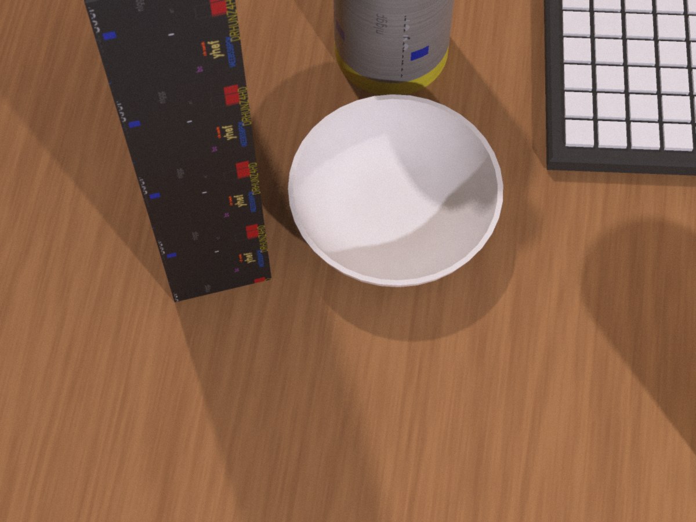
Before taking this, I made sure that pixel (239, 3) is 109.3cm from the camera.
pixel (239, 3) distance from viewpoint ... 109.3cm
